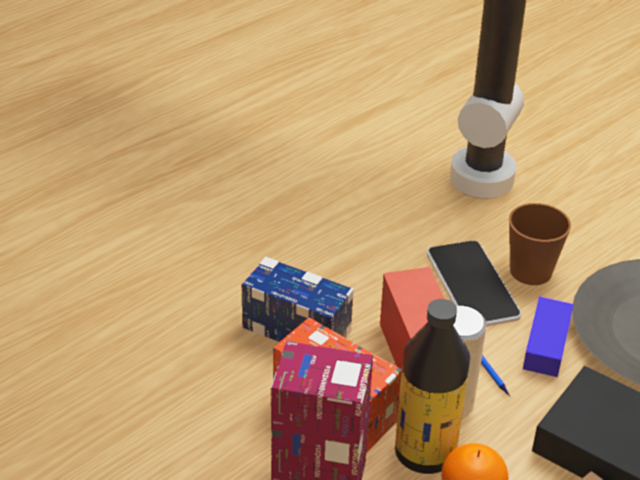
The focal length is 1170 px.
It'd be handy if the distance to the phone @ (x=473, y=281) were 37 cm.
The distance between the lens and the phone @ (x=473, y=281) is 150.4 cm.
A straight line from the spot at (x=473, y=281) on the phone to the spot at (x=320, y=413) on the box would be 42.8 cm long.
